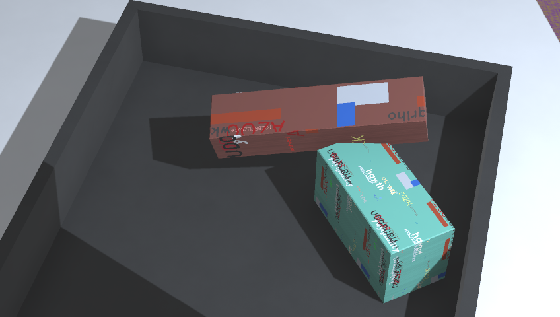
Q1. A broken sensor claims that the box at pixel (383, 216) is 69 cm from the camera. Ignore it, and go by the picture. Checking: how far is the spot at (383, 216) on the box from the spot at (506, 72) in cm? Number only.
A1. 22.8

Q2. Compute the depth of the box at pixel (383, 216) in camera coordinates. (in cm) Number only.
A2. 93.3

